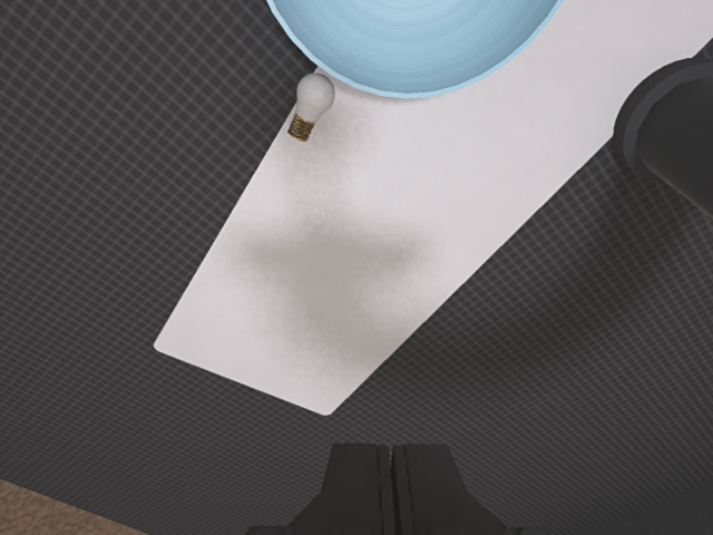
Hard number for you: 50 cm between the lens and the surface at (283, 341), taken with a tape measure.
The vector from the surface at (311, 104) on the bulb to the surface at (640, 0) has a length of 23.6 cm.
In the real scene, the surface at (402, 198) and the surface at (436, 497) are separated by 33 cm, point to point.
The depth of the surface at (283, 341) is 50 cm.
